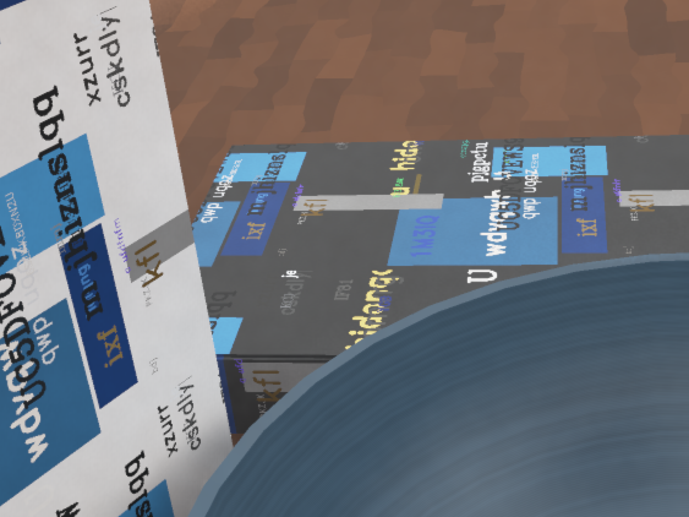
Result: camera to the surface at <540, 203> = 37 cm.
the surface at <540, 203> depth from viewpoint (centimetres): 37
